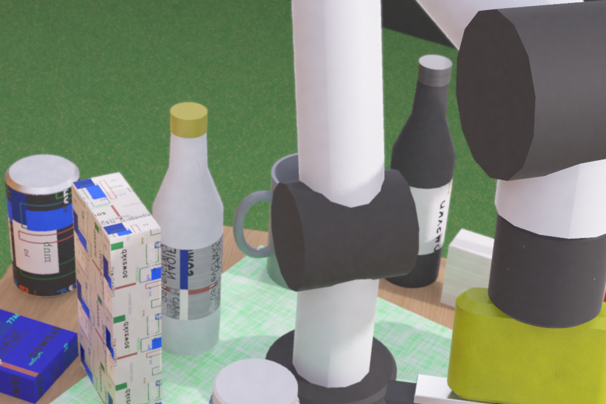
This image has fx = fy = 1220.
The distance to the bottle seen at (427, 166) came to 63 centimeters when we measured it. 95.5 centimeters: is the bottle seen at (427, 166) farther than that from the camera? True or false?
false
